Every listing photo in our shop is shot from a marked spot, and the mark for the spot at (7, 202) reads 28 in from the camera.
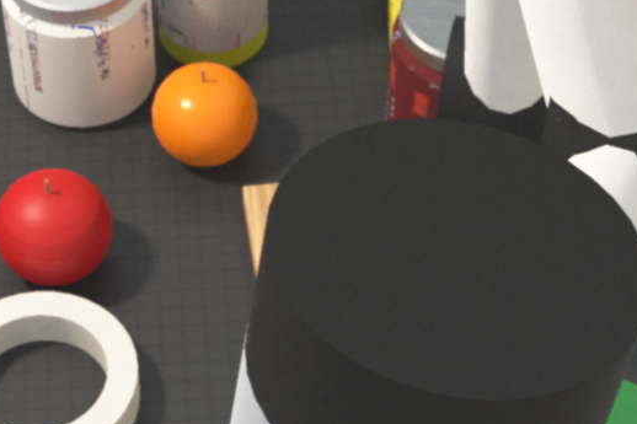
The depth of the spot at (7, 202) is 28 in.
